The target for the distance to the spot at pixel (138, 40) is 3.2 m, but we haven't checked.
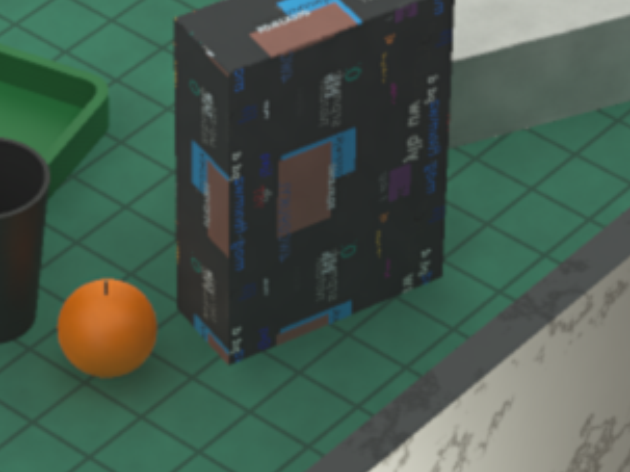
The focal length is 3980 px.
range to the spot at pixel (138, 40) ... 2.7 m
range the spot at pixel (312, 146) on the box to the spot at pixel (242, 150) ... 0.05 m
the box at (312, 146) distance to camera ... 2.38 m
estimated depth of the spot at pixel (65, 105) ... 2.64 m
